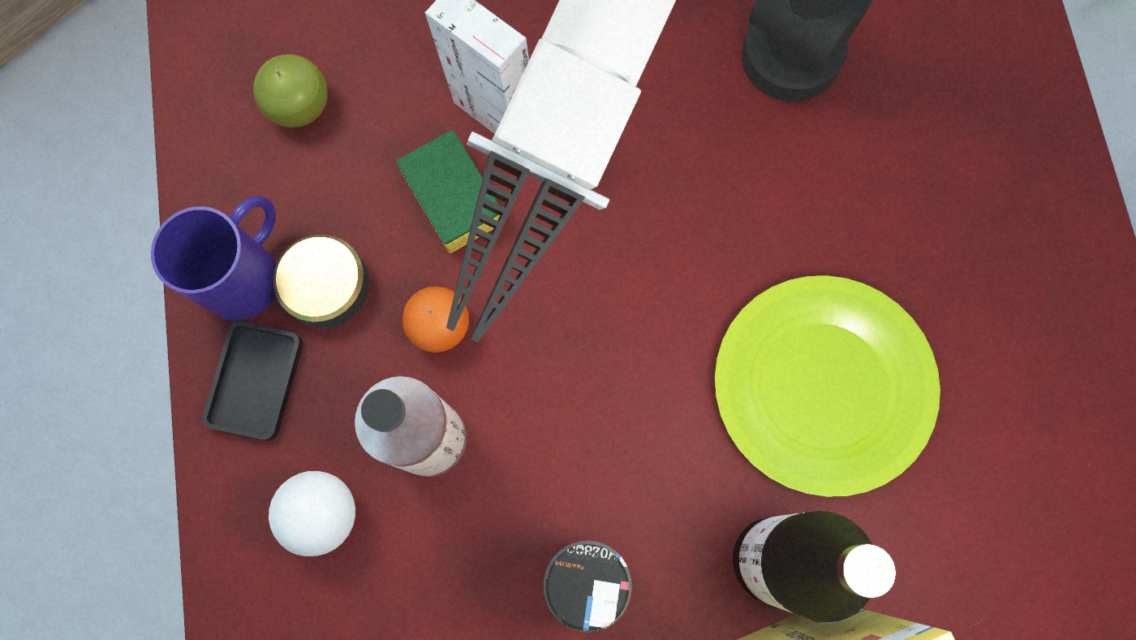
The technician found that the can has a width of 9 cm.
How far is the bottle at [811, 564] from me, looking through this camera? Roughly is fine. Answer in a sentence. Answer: It's 63 cm away.
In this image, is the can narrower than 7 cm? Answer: No.
